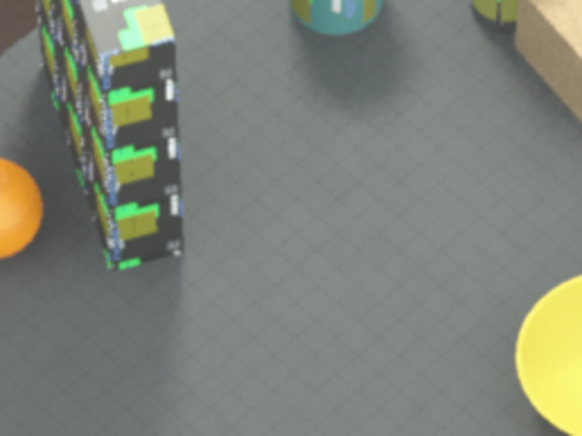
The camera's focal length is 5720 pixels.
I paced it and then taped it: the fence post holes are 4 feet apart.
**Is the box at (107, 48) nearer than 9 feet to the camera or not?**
no

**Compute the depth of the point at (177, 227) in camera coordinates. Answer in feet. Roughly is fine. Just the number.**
14

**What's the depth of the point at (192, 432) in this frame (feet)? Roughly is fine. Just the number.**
14

